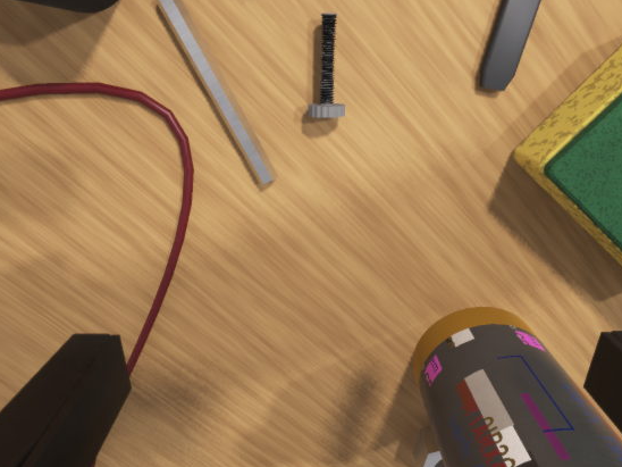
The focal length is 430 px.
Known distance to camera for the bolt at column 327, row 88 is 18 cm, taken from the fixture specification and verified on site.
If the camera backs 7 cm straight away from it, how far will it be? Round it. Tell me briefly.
It works out to 25 cm.

